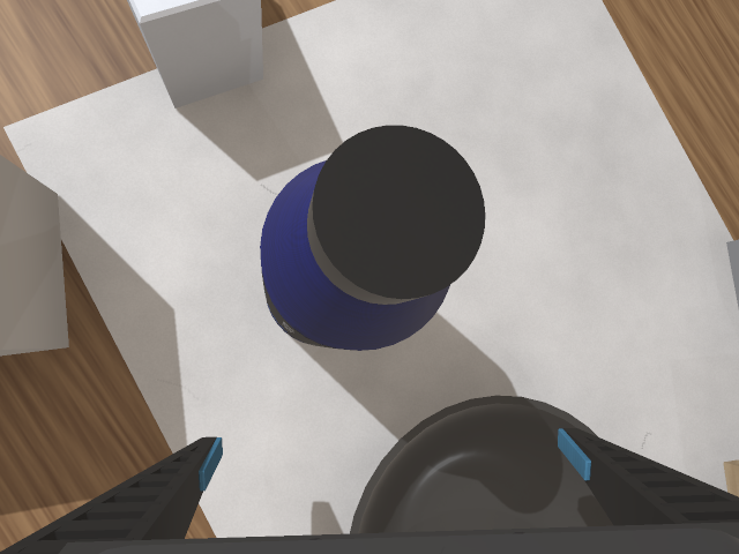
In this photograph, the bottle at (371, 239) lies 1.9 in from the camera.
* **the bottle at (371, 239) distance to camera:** 1.9 in
